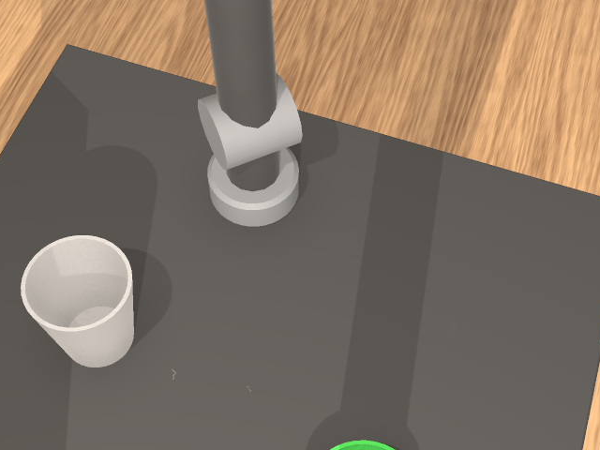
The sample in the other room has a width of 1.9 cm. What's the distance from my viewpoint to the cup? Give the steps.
Actual span ~ 10.1 cm
Edges: (43, 248), (131, 341)
Apparent span = sqrt((131 - 43)**2 + (341 - 248)**2) = 128 px
Focal length ~ 1010 px
Depth = focal length * actual span / apparent span = 1010 * 10.1 / 128 = 79.7 cm
